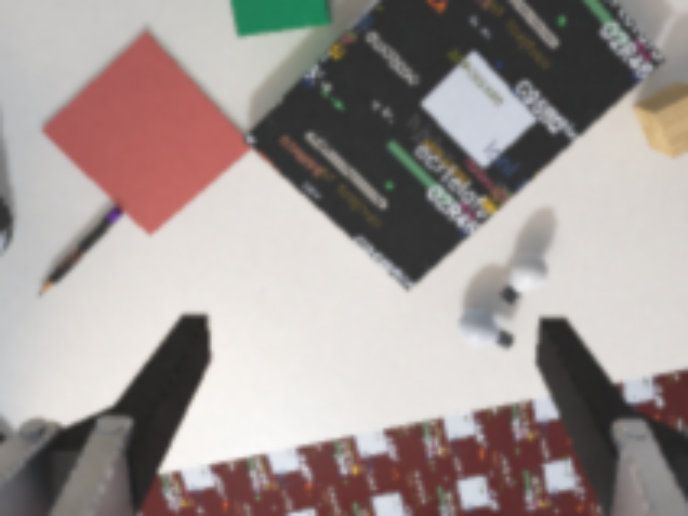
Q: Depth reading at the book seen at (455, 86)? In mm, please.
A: 389 millimeters
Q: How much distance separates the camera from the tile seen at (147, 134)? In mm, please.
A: 427 millimeters
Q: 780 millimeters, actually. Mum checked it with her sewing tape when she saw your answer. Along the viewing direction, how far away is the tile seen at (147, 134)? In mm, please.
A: 780 millimeters
